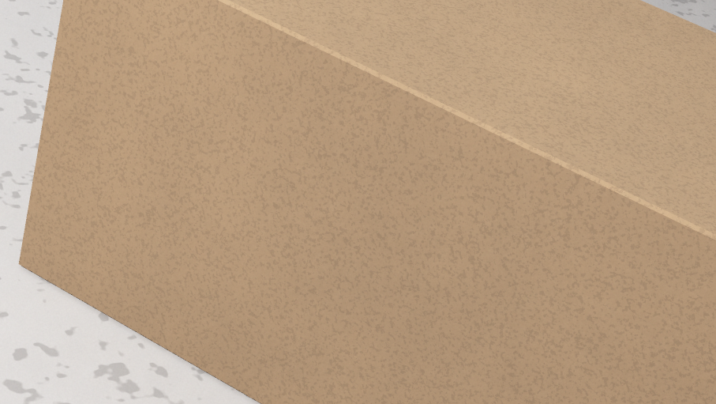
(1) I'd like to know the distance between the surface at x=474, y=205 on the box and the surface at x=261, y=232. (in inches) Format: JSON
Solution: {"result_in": 2.3}
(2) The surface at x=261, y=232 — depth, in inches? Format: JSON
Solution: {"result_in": 13.6}
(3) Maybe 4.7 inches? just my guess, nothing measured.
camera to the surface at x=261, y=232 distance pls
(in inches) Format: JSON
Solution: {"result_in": 13.6}
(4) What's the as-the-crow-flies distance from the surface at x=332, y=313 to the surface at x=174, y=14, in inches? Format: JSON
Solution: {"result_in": 3.1}
